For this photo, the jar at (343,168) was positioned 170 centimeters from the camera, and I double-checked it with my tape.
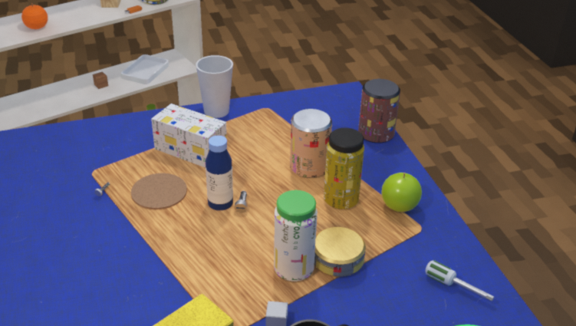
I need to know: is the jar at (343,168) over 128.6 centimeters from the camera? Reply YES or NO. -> YES.
